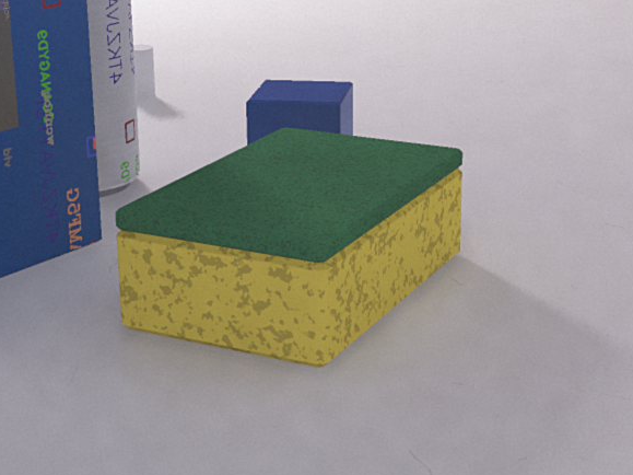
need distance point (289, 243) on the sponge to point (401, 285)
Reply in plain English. Around 64 mm, point to point.
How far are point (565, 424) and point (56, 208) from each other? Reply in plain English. Close to 204 mm.
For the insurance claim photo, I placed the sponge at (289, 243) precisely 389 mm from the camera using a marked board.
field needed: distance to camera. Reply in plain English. 389 mm, going by the figure you gave.
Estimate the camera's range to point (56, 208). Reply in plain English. It's 485 mm away.
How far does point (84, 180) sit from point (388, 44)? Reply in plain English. 392 mm
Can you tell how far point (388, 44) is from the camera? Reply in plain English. That's 850 mm.
